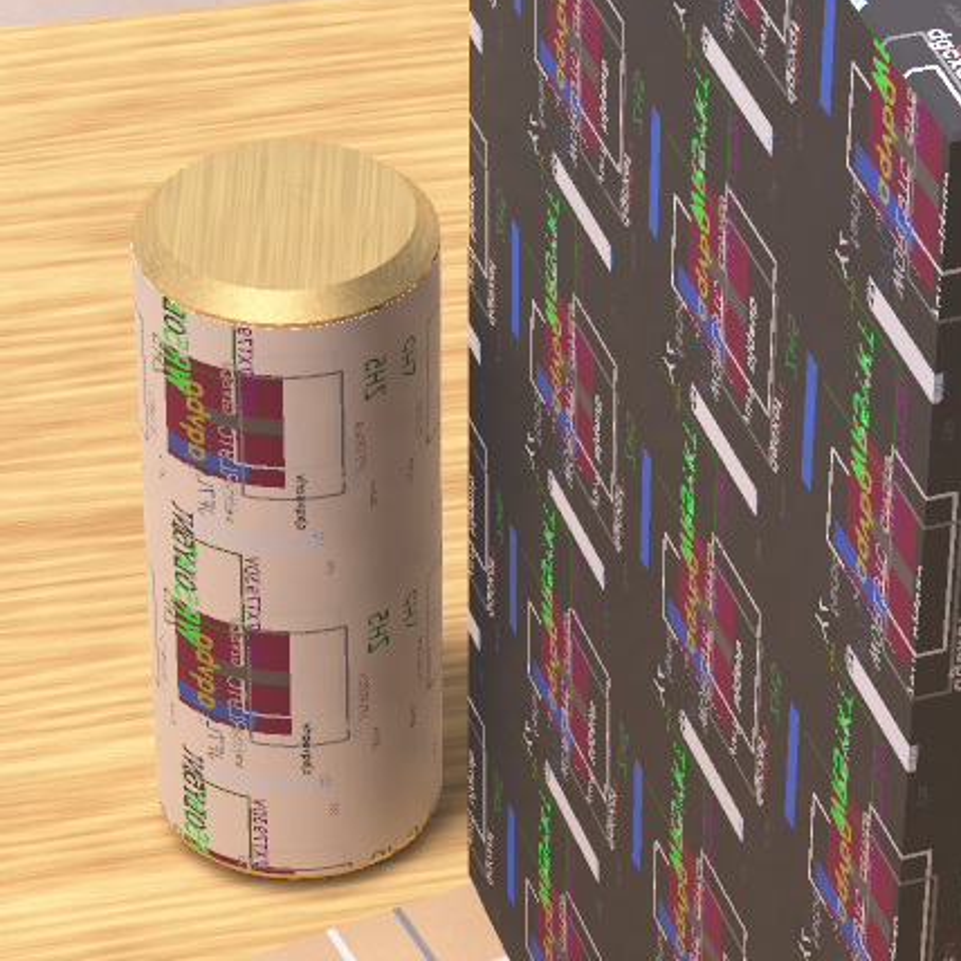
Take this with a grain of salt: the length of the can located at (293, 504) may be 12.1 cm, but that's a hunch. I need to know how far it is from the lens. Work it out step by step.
Actual size: about 13.9 cm
Edge pixels: (283, 139), (300, 878)
Size in the image = sqrt((300 - 283)^2 + (878 - 139)^2) = 739 px
Focal length: about 5290 px
Distance from the camera = focal length * actual size / size in the image = 5290 * 13.9 / 739 = 99.5 cm
